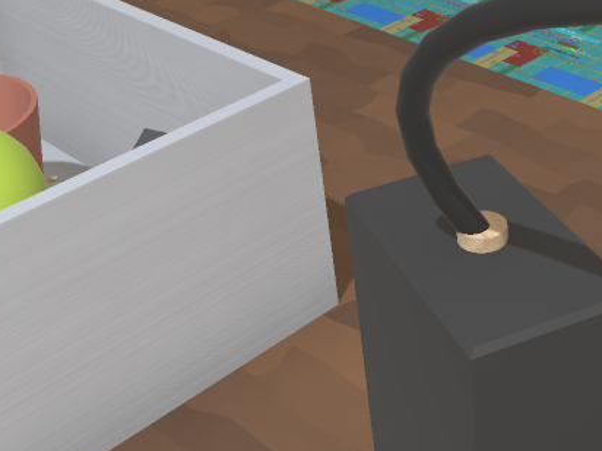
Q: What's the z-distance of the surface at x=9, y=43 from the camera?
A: Seen from the camera, the surface at x=9, y=43 lies at a depth of 687 mm.
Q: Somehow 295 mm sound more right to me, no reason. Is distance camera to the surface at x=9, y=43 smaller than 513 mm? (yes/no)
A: no
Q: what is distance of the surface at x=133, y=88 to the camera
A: The depth of the surface at x=133, y=88 is 588 mm.
